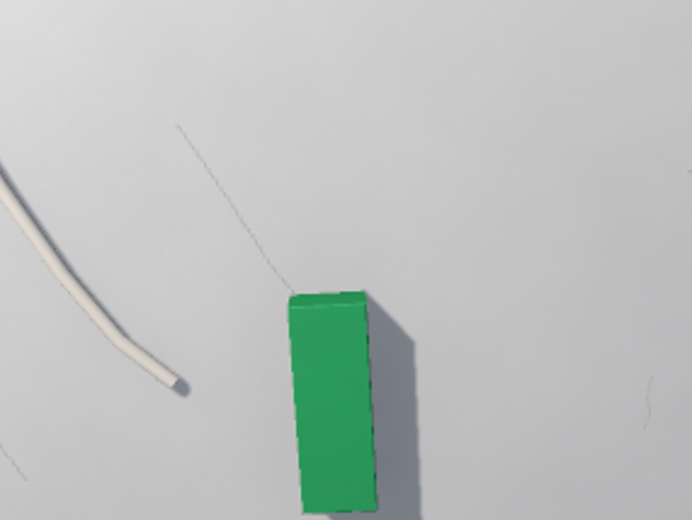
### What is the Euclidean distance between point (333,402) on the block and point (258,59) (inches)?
approximately 4.3 inches

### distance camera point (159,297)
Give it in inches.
approximately 12.3 inches

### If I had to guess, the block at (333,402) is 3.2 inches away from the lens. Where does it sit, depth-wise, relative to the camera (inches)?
approximately 11.8 inches

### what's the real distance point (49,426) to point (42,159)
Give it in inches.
approximately 3.5 inches

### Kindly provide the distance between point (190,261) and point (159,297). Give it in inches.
approximately 0.6 inches

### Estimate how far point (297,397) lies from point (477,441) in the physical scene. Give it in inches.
approximately 2.6 inches

